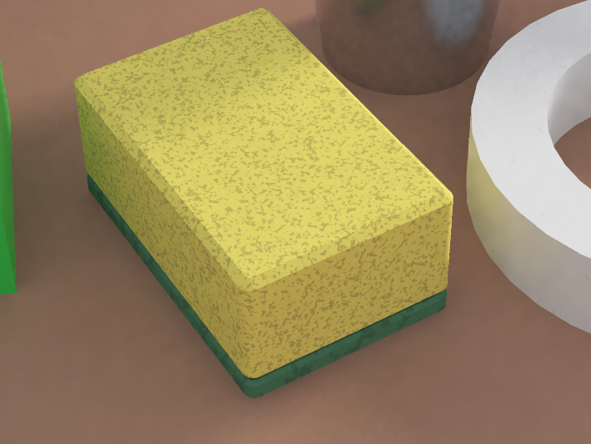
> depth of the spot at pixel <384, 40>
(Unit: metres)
0.447 m
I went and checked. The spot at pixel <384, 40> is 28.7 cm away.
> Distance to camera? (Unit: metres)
0.287 m
